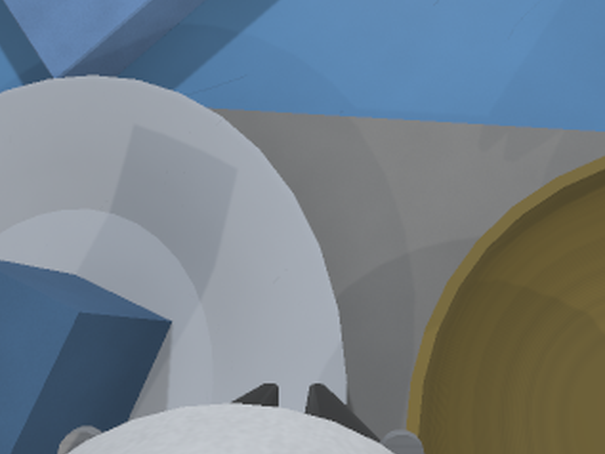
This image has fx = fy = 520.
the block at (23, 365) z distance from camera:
15 centimeters
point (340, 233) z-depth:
19 centimeters
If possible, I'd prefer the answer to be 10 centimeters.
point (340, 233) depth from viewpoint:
19 centimeters
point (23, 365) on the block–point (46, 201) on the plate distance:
9 centimeters
